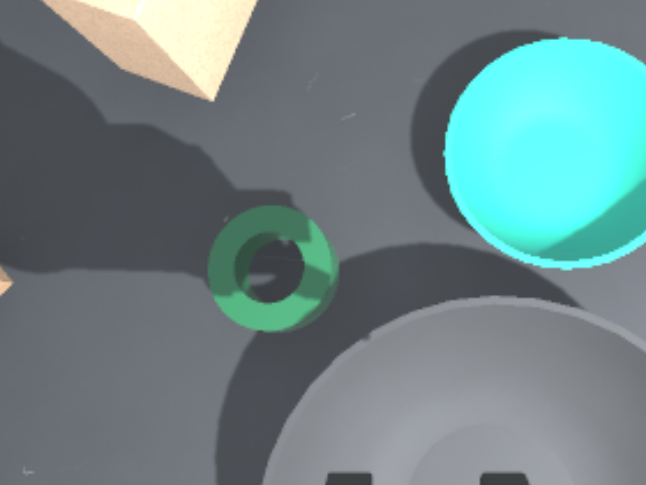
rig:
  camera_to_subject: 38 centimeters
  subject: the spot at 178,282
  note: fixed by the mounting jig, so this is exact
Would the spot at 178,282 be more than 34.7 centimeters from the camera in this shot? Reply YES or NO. YES
